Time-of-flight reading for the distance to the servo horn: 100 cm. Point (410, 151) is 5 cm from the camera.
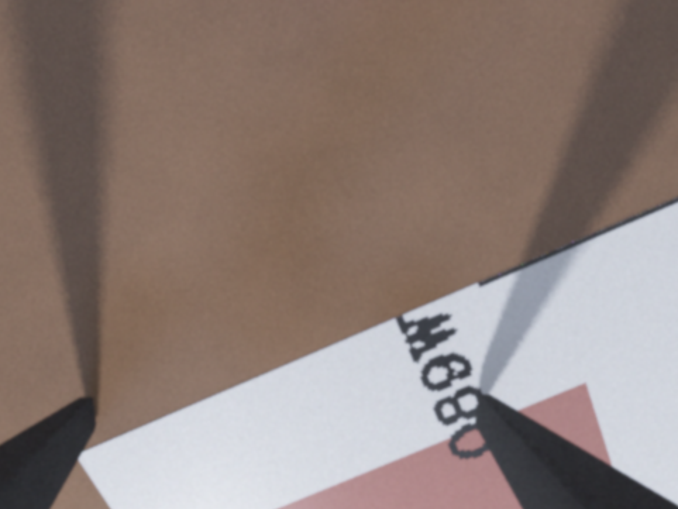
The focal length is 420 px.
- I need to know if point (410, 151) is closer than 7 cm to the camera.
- yes
